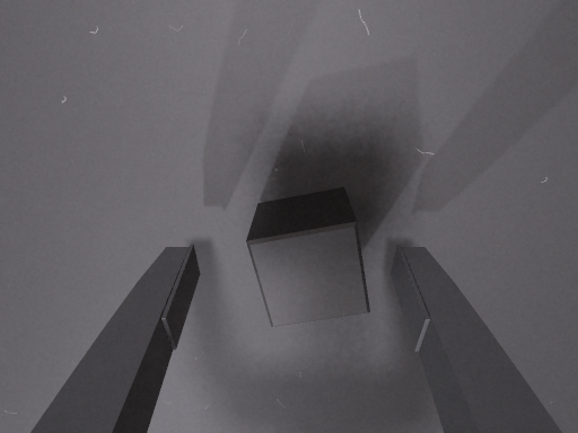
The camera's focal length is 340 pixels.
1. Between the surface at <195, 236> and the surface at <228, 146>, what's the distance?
3.7 cm.
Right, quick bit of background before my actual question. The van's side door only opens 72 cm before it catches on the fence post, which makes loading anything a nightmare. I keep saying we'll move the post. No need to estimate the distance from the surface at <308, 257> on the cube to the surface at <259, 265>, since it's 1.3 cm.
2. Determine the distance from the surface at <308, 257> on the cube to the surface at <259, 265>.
1.3 cm.
